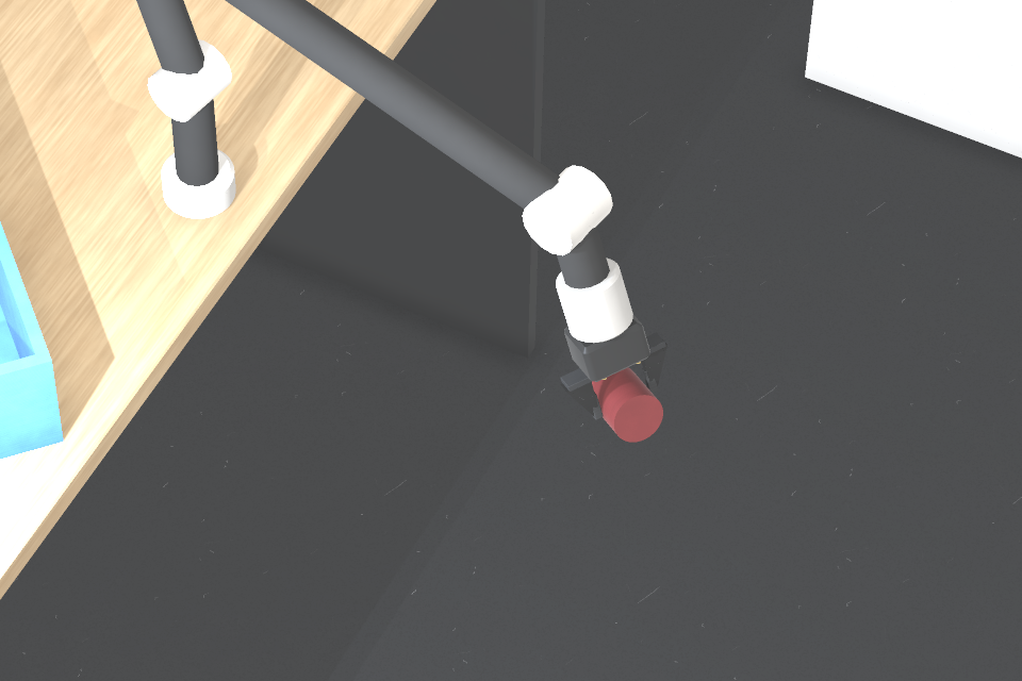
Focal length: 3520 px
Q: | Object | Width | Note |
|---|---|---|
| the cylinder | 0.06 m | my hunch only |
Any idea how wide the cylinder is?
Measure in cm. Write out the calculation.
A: Distance from the camera ≈ 316.2 cm
Edge pixels: (606, 379), (651, 433)
Size in pixels = √((651 − 606)² + (433 − 379)²) = 70 px
Real size = distance from the camera × size in pixels ÷ focal length = 316.2 × 70 ÷ 3520 = 6.3 cm
